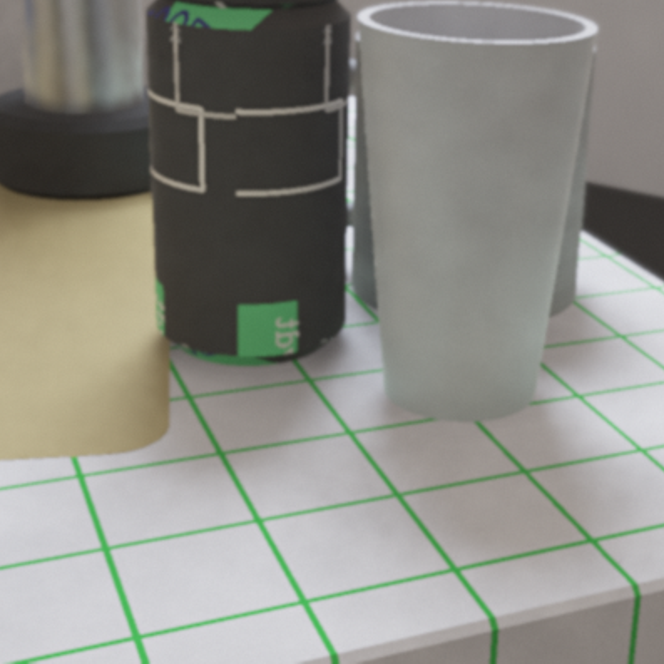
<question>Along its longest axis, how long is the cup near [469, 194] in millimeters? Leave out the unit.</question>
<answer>126</answer>
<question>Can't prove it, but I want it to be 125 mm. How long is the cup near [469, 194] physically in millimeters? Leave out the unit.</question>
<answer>126</answer>
